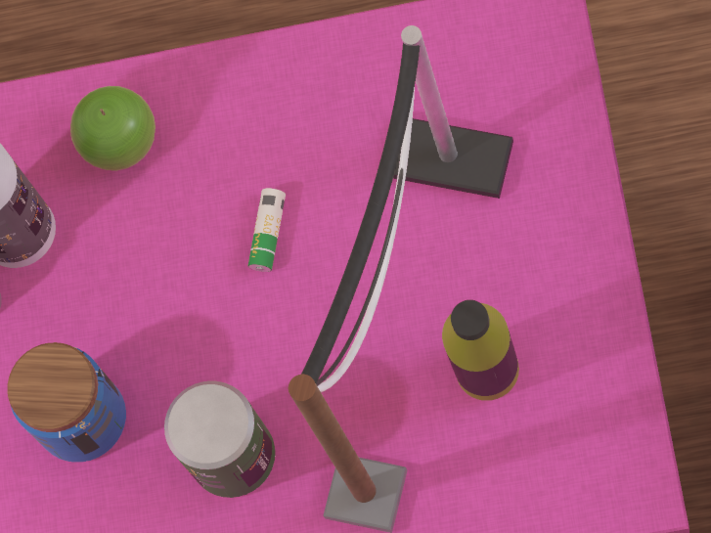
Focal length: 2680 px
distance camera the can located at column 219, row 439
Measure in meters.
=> 2.17 metres
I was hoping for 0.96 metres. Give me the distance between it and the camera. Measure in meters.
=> 2.17 metres
